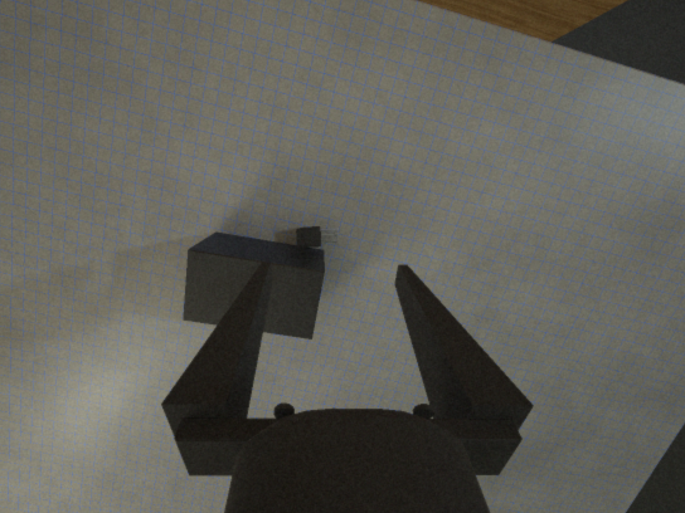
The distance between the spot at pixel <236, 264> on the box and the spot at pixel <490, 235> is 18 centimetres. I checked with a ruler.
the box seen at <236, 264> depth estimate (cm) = 16.8
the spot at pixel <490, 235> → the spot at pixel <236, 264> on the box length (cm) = 18
